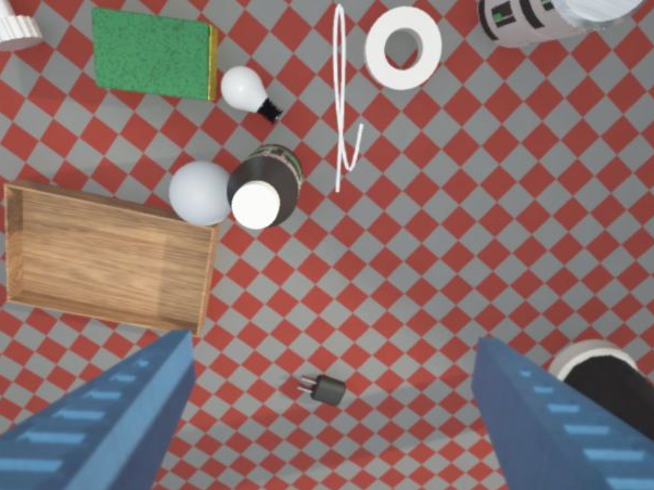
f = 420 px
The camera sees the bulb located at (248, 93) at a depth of 0.34 m.
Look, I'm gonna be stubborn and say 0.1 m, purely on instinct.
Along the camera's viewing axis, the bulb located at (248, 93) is 0.34 m out.
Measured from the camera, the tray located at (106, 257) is 0.42 m away.
